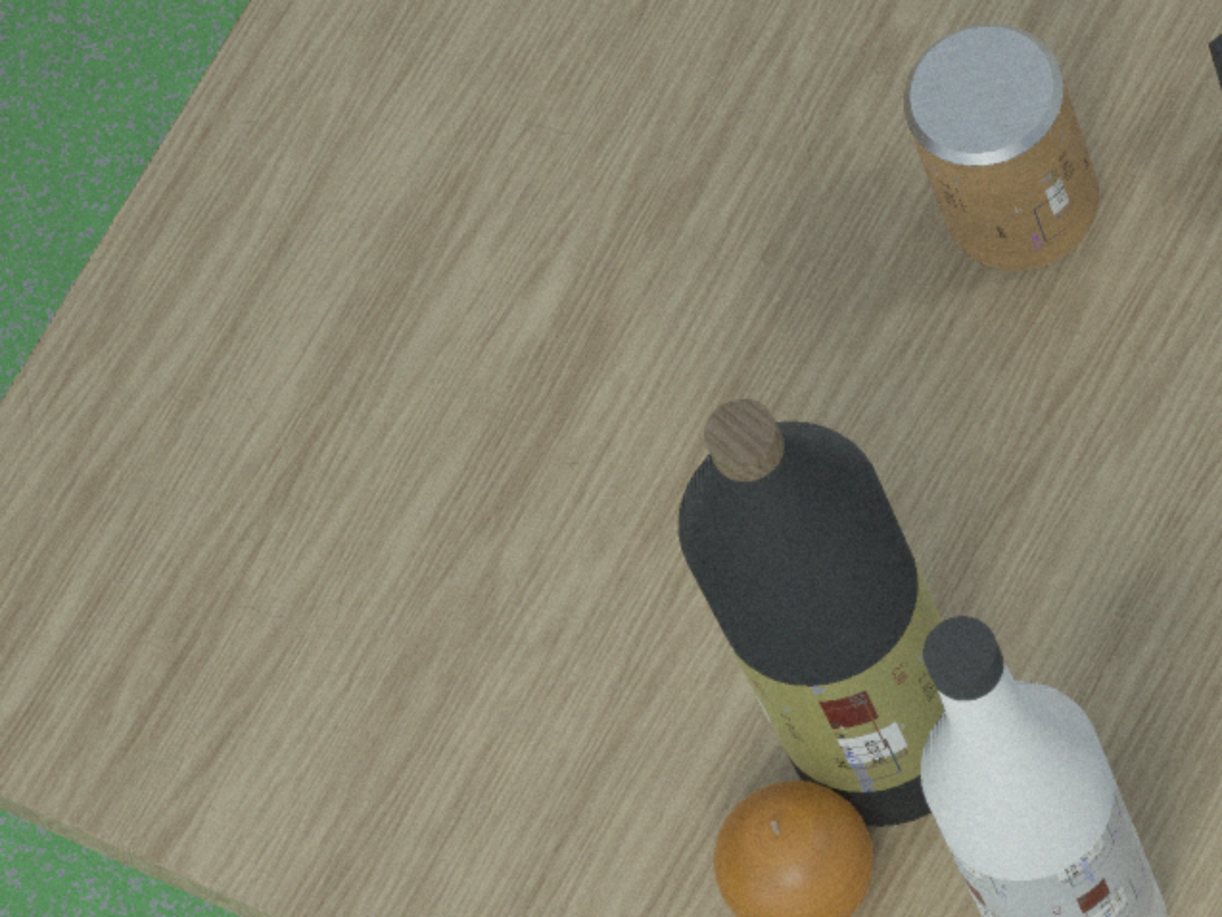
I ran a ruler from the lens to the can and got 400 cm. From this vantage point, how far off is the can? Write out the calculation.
Depth ≈ 400.0 cm (as stated)
No estimate is needed, so the answer is 400.0 cm.
